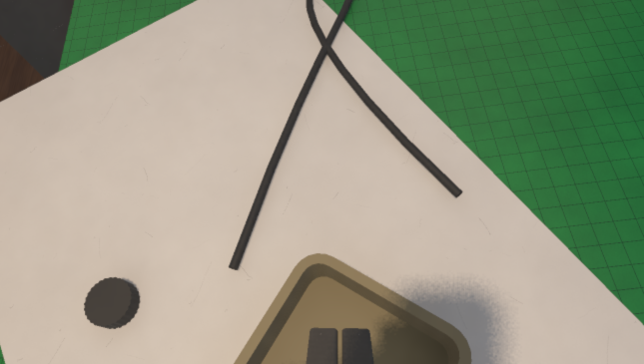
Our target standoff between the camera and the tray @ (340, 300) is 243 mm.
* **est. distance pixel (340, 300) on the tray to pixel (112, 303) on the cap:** 153 mm.
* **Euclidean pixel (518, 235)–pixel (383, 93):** 152 mm.
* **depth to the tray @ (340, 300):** 293 mm.
